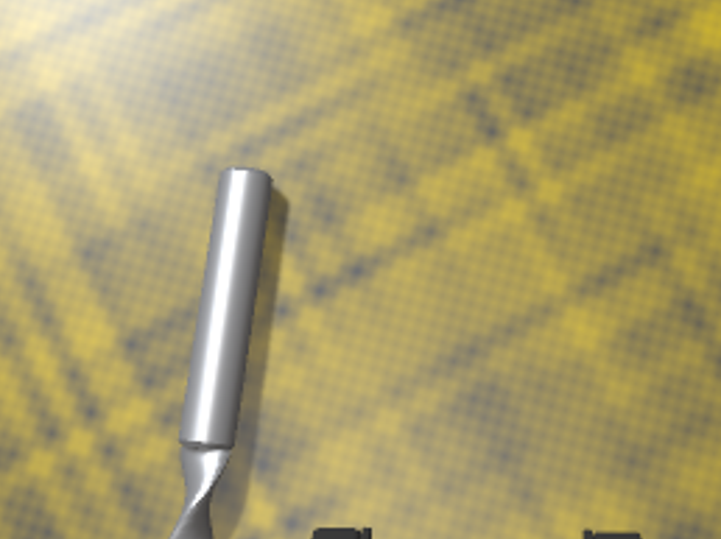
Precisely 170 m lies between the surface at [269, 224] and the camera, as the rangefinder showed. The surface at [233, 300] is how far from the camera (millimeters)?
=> roughly 162 mm
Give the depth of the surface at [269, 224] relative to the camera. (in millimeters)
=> Roughly 171 mm. The 170 m figure must have the wrong number or unit.
